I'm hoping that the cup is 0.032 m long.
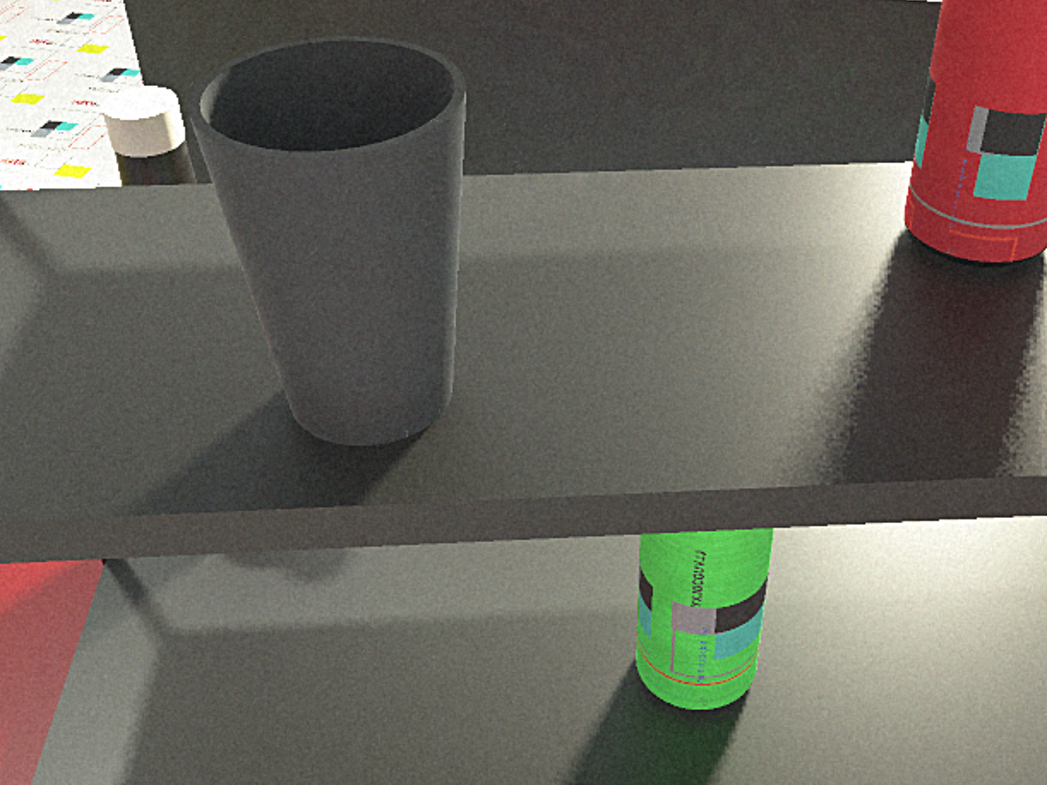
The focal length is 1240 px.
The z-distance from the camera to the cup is 0.308 m.
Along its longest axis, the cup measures 0.114 m.
